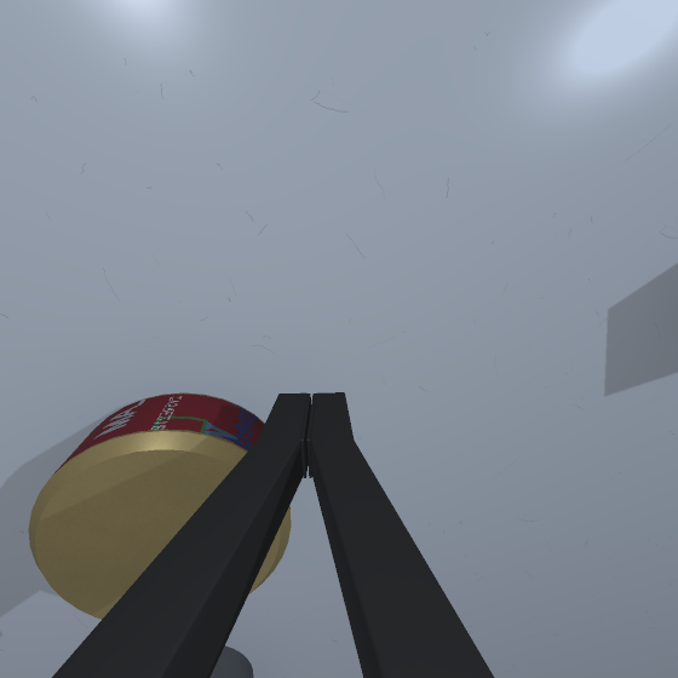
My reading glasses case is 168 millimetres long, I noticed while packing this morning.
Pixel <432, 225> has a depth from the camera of 135 millimetres.
